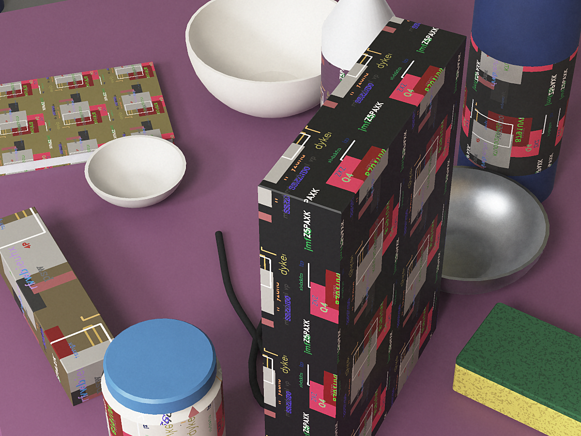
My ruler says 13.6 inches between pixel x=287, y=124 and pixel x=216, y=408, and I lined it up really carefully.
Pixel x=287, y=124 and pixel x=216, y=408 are 13.6 inches apart.
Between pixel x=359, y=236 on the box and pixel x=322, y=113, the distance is 2.6 inches.
